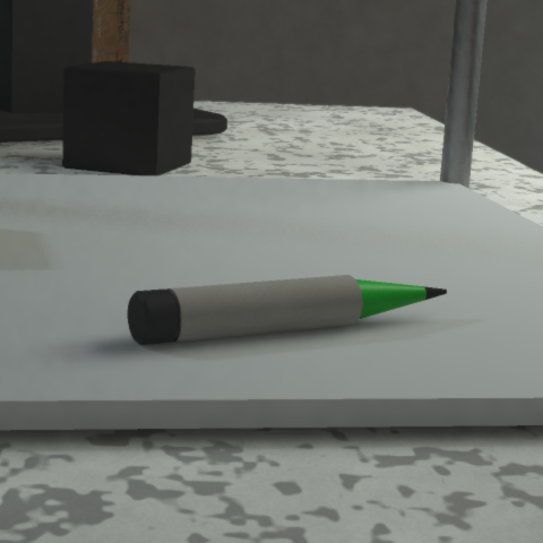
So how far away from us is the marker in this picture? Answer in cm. 33.9
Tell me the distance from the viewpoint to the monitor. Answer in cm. 78.8
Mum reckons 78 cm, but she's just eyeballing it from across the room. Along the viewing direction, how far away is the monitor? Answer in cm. 78.8
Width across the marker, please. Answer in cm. 1.4
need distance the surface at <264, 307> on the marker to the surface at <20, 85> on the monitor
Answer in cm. 48.3
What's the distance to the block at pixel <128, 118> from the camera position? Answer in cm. 64.7
